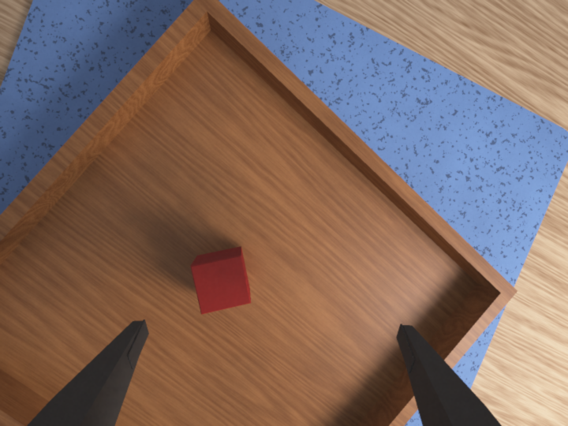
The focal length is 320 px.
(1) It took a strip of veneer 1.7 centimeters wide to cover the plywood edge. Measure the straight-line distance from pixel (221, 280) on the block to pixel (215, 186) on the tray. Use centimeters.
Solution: 5.4
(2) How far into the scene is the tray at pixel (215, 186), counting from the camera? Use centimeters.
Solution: 18.5
